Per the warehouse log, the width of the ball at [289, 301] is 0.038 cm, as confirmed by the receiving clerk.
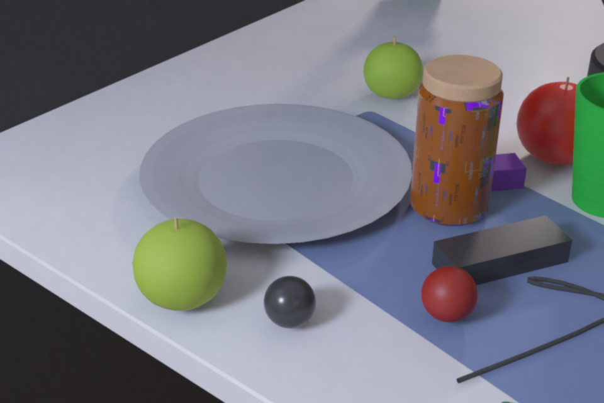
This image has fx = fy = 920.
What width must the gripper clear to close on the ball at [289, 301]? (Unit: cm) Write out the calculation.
0.038 cm can't be right, so I'll go by the picture.
Depth ≈ 68.5 cm
Edges: (263, 302), (315, 302)
Apparent size = 315 - 263 = 52 px
Real size = depth · apparent size / focal length = 68.5 · 52 / 920 = 3.9 cm
